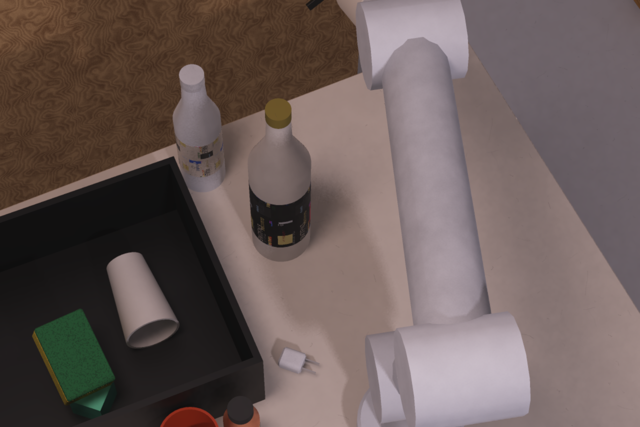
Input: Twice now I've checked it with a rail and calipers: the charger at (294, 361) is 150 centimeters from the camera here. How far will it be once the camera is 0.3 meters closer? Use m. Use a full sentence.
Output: It works out to 1.2 meters.
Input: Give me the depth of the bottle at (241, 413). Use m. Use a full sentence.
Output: The depth at the bottle at (241, 413) is 1.38 meters.
